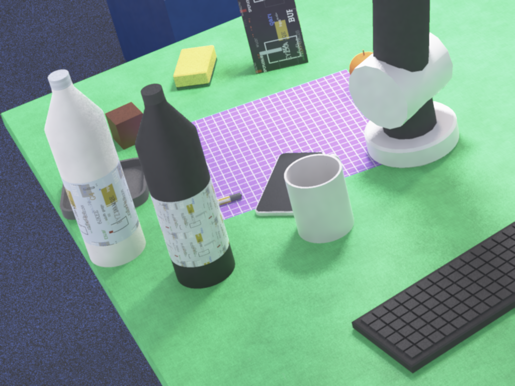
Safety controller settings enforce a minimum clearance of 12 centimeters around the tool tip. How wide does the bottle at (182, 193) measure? 9 centimeters
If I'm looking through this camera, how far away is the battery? 227 centimeters
